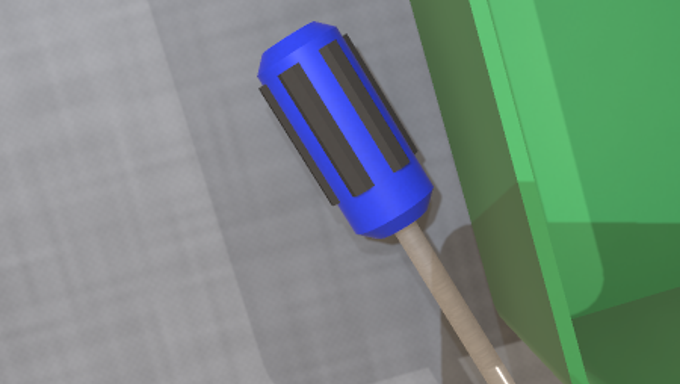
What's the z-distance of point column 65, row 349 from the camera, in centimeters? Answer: 18.7 cm
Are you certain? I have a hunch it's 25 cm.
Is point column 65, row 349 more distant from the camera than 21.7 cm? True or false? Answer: False
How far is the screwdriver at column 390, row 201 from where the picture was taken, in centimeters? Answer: 16.9 cm
